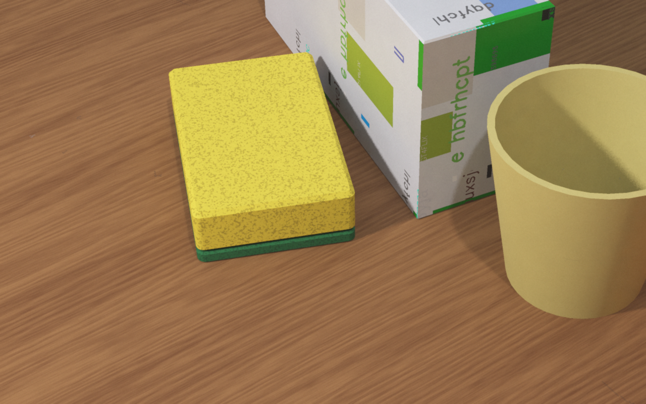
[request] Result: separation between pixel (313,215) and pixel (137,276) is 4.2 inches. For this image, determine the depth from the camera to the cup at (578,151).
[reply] 29.2 inches.
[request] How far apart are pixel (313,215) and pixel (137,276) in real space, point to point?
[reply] 4.2 inches.
